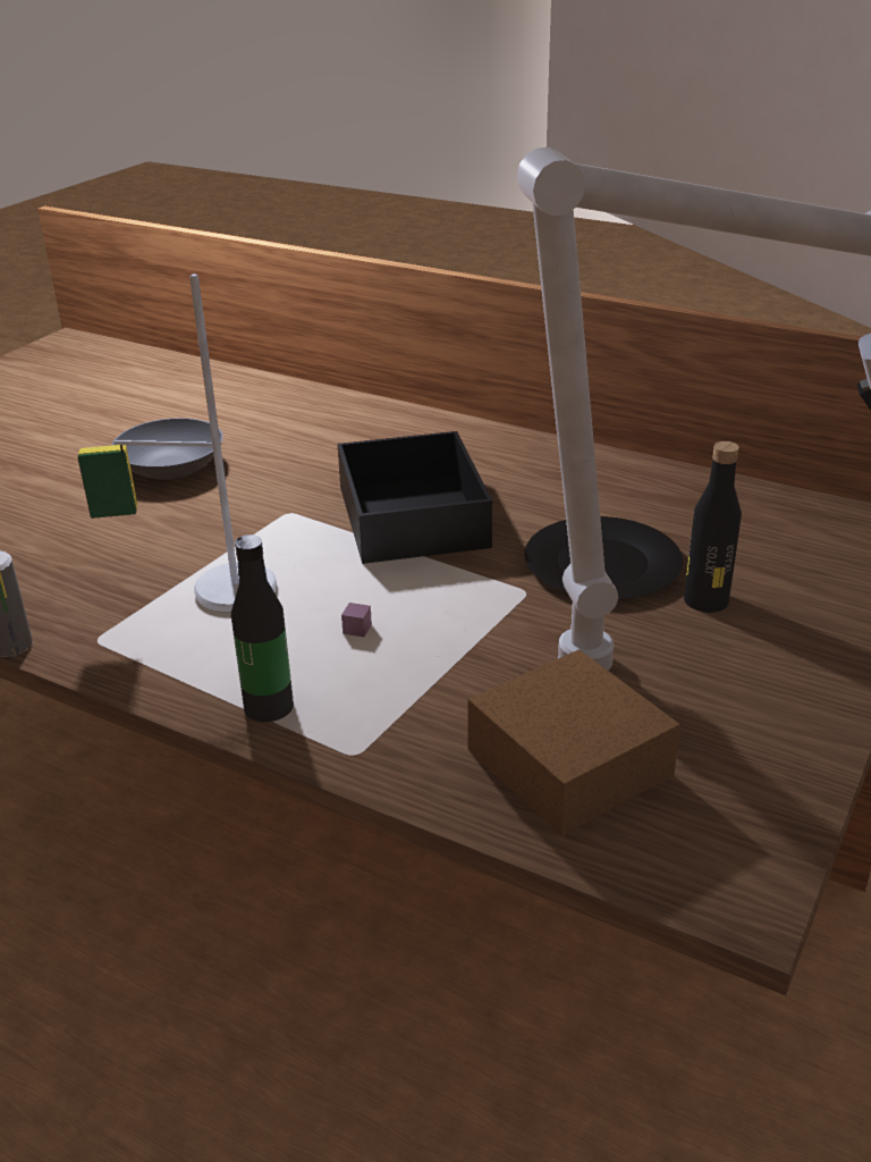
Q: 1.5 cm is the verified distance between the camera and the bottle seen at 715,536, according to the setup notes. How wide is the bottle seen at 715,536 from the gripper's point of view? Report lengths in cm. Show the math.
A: 1.5 cm can't be right, so I'll go by the picture.
Depth ~ 147.9 cm
Edges: (693, 523), (738, 530)
Apparent span = sqrt((738 - 693)**2 + (530 - 523)**2) = 46 px
Focal length ~ 1150 px
Real span = depth * apparent span / focal length = 147.9 * 46 / 1150 = 5.9 cm
